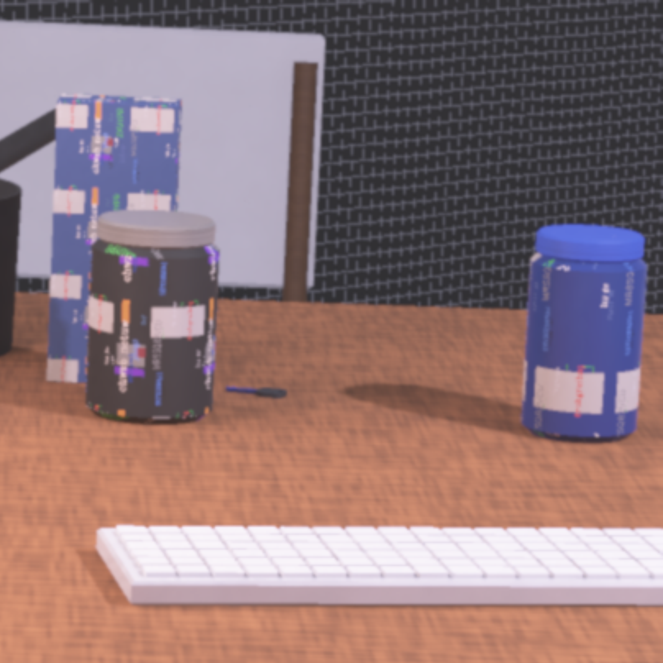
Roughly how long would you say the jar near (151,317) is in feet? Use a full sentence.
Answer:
The true length of the jar near (151,317), not its pixel size, is 0.5 feet.
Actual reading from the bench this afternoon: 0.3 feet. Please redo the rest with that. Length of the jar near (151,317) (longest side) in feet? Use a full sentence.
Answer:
The span of the jar near (151,317) along its longest direction is 0.3 feet.
